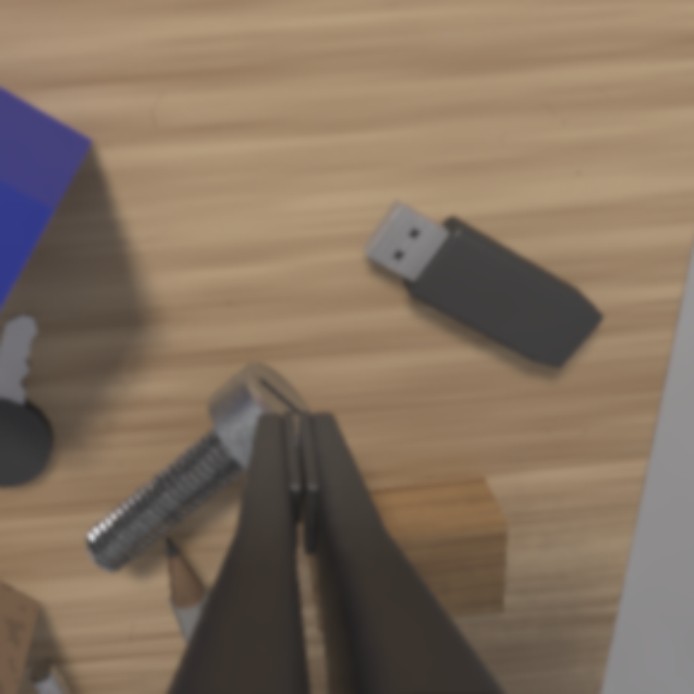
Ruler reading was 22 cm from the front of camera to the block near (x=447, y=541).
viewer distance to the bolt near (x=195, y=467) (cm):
20
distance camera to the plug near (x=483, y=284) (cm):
19
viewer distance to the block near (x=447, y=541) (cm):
22
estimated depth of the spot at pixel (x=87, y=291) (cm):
19
